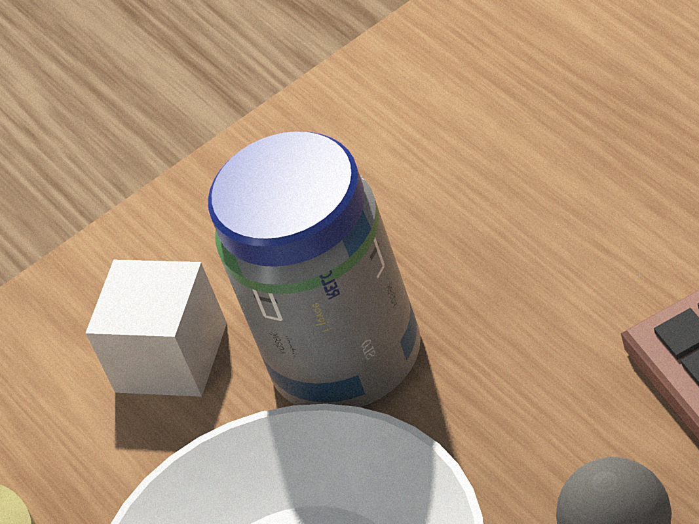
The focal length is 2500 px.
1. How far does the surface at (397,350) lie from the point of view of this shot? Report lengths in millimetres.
~940 mm.
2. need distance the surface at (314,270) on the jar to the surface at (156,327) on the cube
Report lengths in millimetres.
~91 mm.
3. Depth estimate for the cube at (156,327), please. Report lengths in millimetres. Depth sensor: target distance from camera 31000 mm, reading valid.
Roughly 955 mm. The 31000 mm figure must have the wrong number or unit.
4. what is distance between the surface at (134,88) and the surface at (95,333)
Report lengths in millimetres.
~1459 mm.
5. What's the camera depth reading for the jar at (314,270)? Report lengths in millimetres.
~892 mm.
